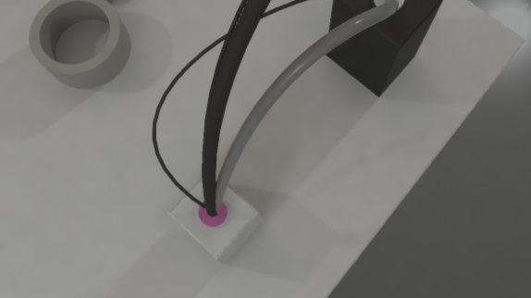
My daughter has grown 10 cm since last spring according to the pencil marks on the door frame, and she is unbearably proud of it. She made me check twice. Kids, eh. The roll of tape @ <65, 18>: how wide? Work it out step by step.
Distance ≈ 67.3 cm
Endpoints: (46, 4), (117, 75)
Size in pixels = √((117 - 46)² + (75 - 4)²) = 100 px
Focal length ≈ 610 px
Physical size = distance · size in pixels / focal length = 67.3 · 100 / 610 = 11.0 cm
